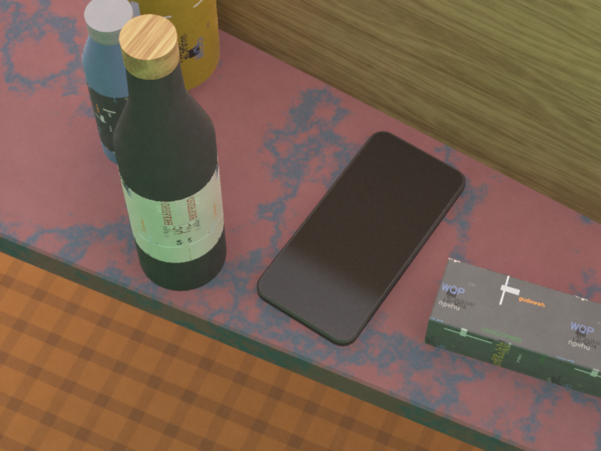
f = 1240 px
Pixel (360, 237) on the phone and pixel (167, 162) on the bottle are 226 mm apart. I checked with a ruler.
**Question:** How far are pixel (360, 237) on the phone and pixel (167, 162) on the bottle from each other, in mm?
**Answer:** 226 mm.

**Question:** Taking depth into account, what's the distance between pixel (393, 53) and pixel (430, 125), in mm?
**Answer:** 82 mm.

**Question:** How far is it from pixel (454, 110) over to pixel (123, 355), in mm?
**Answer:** 972 mm.

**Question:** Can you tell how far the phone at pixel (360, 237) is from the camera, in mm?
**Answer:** 1017 mm.

